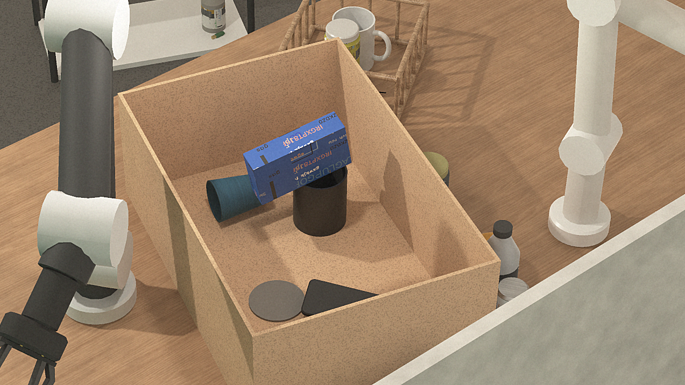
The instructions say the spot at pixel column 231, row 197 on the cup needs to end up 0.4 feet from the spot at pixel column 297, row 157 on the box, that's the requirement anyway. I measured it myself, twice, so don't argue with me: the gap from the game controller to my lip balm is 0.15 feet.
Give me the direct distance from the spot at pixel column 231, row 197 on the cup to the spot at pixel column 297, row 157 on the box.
0.5 feet
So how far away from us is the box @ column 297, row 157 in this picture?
9.5 feet
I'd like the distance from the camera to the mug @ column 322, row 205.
9.7 feet
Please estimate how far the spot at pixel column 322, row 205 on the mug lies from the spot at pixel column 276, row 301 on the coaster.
0.6 feet
